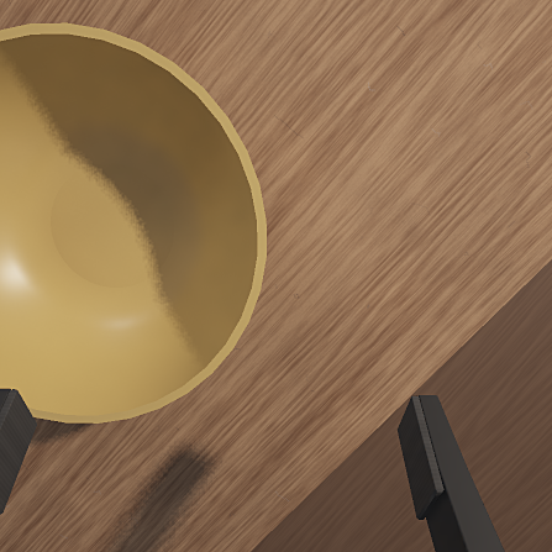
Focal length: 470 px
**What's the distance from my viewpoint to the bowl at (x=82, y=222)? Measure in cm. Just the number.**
19.5

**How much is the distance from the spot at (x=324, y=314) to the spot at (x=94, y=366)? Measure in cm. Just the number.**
9.6

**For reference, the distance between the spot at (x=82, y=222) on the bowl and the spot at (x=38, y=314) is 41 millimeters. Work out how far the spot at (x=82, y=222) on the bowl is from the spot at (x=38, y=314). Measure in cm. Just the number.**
4.1

